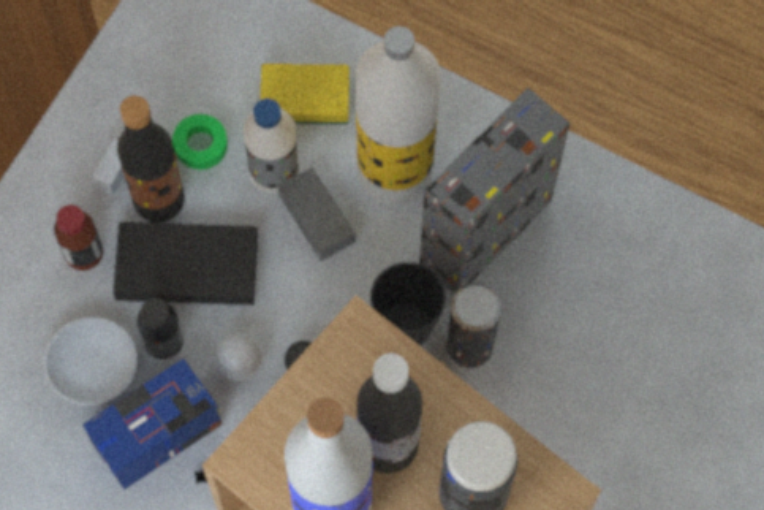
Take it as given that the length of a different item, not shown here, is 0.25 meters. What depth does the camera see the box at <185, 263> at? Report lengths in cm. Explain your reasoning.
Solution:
Physical size: about 15.5 cm
Endpoints: (115, 261), (254, 265)
Size in pixels = sqrt((254 - 115)^2 + (265 - 261)^2) = 139 px
Focal length: about 1850 px
Distance from the camera = focal length * physical size / size in pixels = 1850 * 15.5 / 139 = 206.3 cm
